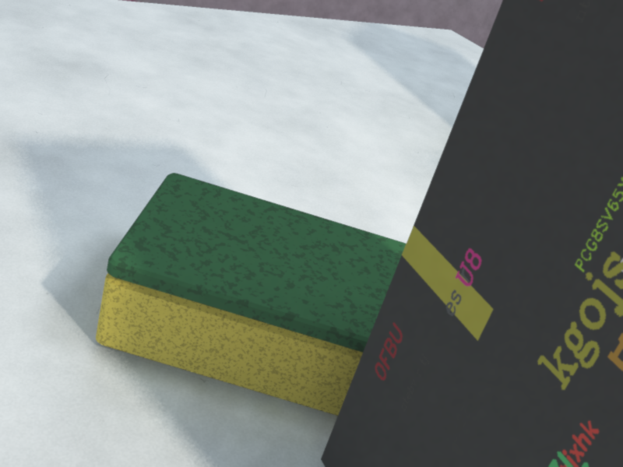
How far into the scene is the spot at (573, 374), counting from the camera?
About 14.7 cm.
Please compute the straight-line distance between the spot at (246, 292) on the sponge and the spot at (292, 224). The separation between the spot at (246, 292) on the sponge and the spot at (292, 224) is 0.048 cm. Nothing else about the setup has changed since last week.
It looks closer to 5 cm, so I'd double-check that 0.048 cm.
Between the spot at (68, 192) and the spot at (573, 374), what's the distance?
About 23.6 cm.
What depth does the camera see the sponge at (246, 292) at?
About 23.5 cm.
